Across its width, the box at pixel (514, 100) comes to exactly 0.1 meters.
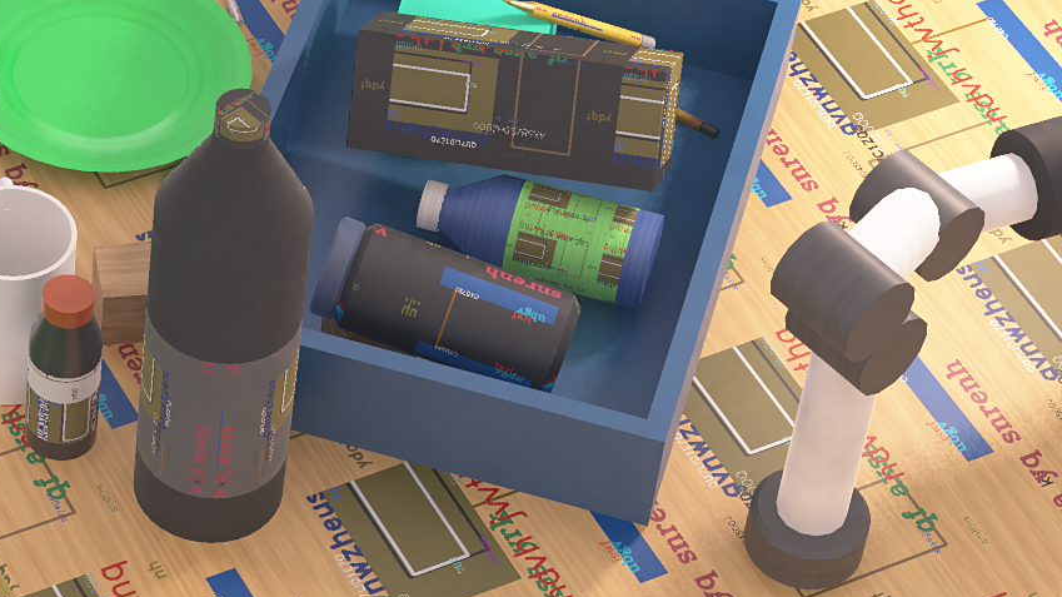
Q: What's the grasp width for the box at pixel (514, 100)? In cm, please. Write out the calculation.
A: Real span ≈ 10.0 cm (given)
So the width is 10.0 cm.
